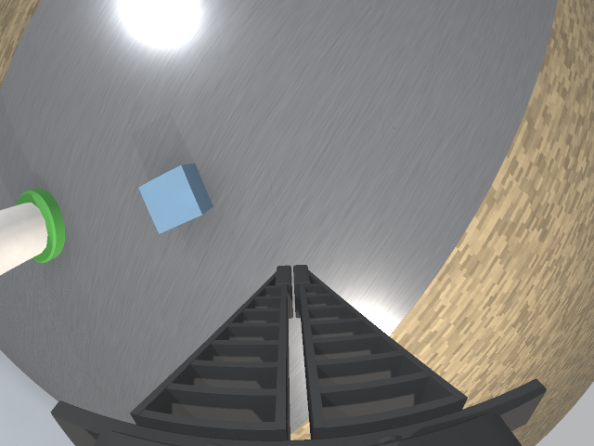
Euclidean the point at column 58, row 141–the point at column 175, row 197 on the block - 7.3 inches
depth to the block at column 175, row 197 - 8.2 inches
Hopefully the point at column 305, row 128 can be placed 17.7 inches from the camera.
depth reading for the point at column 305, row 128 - 9.2 inches
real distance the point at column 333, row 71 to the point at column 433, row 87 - 4 inches
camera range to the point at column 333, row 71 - 8.7 inches
